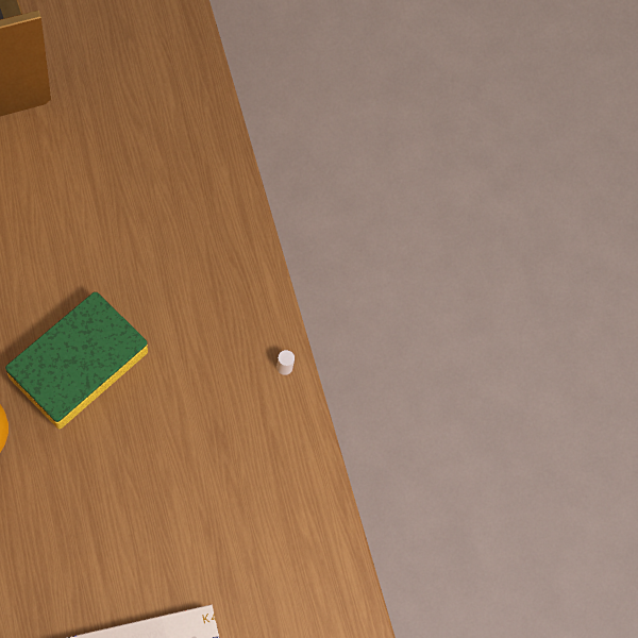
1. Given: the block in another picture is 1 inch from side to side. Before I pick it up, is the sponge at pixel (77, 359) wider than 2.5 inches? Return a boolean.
true
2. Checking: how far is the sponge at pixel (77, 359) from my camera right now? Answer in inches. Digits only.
45.6
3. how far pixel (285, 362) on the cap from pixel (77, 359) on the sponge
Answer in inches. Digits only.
7.6
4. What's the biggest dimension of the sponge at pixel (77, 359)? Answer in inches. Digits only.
4.6
